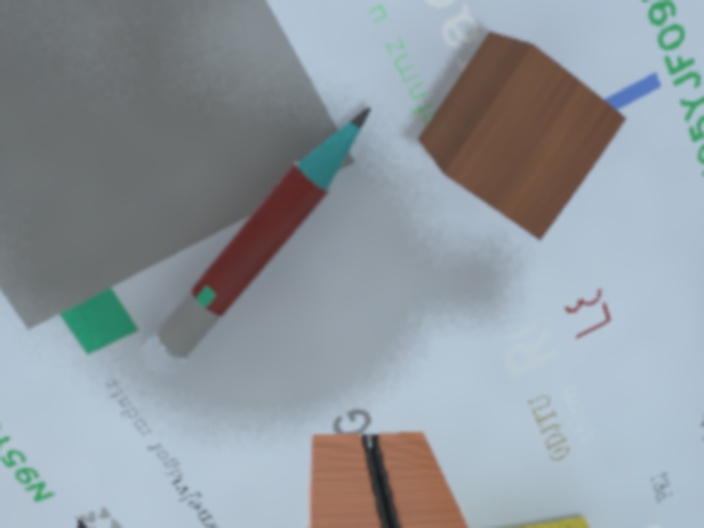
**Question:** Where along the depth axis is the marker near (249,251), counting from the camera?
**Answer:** about 18.7 centimeters

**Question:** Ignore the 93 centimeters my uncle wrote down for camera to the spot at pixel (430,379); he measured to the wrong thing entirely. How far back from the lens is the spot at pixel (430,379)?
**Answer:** about 21.9 centimeters

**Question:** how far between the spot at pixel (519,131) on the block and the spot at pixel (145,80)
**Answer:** about 9.4 centimeters

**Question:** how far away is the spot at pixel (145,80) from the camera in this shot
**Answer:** about 18 centimeters

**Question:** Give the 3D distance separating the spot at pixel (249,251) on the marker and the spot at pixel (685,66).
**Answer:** about 13.2 centimeters

